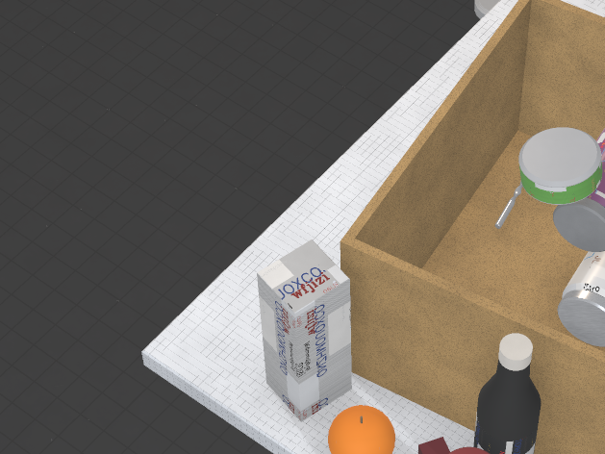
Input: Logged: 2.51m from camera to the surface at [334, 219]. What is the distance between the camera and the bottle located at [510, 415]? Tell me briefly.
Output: Depth: 2.06m.
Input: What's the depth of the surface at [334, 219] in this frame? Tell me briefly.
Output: 2.51m from the camera.
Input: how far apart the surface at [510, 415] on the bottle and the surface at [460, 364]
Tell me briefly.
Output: Straight line: 0.14m.
